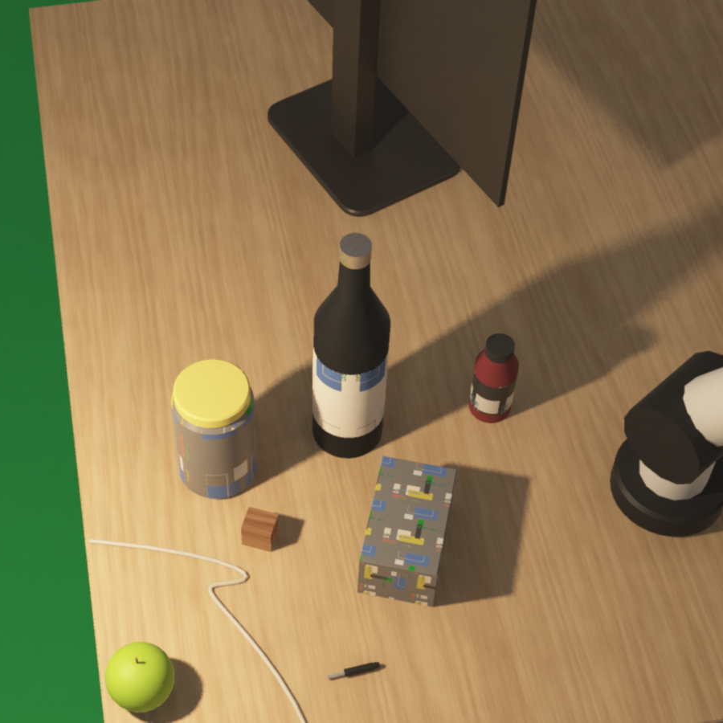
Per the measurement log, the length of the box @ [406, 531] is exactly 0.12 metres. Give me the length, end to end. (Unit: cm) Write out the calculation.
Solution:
Actual size = 12.0 cm (given)
No estimate is needed, so the answer is 12.0 cm.
